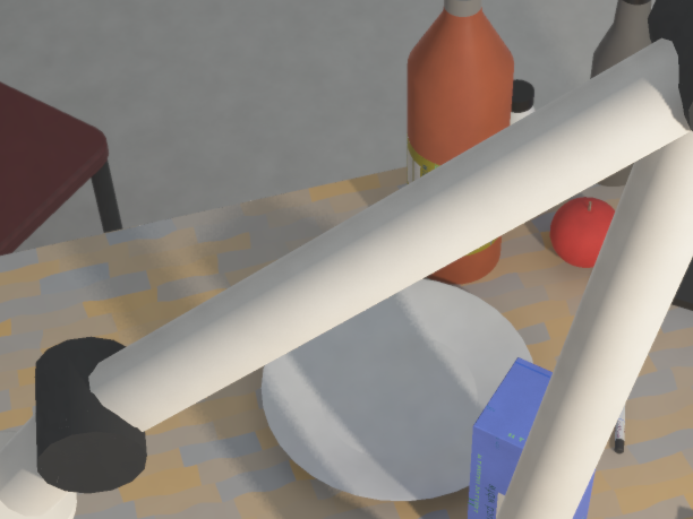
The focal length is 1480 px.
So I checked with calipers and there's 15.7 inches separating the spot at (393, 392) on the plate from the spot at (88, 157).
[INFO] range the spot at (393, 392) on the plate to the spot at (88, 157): 15.7 inches
